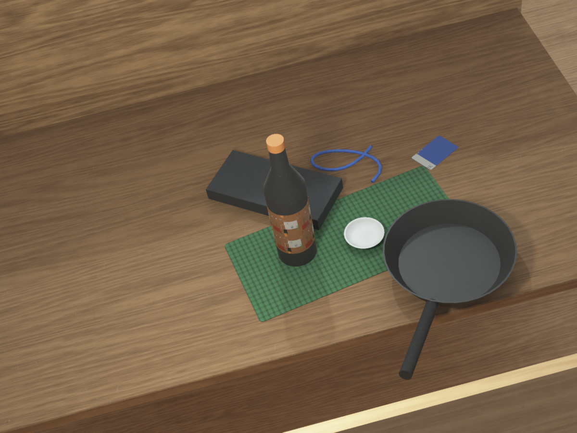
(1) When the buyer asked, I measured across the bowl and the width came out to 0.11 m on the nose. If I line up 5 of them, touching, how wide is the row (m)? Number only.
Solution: 0.55
